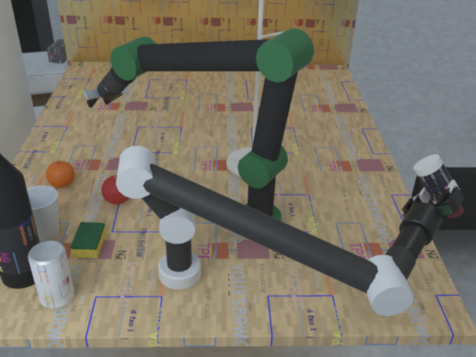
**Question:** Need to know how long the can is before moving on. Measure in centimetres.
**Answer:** 13.3 cm

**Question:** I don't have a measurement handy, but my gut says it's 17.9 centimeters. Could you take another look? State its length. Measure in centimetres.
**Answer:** 13.3 cm

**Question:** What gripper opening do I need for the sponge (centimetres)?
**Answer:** 6.2 cm

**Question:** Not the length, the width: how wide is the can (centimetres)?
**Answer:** 6.3 cm

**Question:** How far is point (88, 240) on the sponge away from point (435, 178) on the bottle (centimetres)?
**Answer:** 72.1 cm

